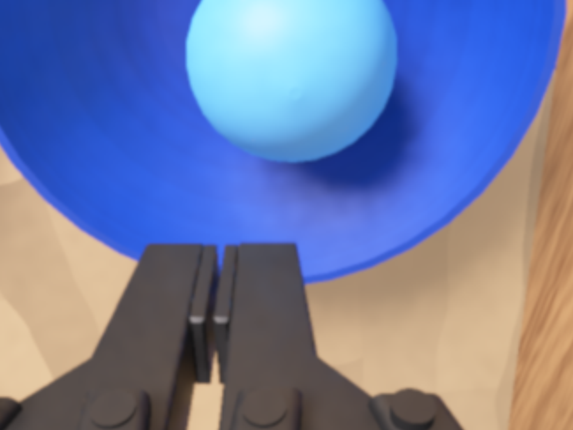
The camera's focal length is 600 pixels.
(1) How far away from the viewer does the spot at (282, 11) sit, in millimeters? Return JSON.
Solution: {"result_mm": 135}
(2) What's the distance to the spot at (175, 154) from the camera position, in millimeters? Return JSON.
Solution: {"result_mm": 198}
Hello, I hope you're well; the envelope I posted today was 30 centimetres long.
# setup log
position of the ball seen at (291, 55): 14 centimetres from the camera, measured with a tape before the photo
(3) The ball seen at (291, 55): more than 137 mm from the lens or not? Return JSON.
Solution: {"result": true}
